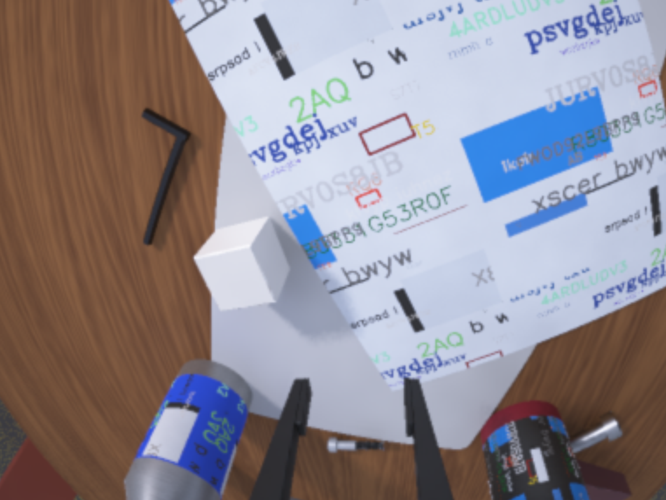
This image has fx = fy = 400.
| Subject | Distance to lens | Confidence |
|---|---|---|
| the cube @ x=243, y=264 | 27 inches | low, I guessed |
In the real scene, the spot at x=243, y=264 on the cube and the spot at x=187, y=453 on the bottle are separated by 4.7 inches, point to point.
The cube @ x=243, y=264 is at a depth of 7.2 inches.
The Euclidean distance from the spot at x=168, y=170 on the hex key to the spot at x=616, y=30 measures 9.3 inches.
